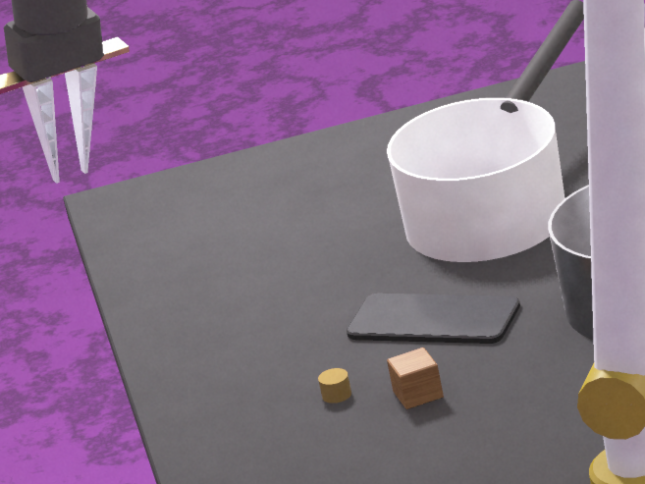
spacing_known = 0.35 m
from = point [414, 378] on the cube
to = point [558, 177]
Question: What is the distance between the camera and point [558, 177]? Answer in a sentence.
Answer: The distance from the camera to point [558, 177] is 3.63 m.

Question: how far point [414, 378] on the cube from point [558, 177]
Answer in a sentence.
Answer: A string stretched from point [414, 378] on the cube to point [558, 177] would measure 0.35 m.

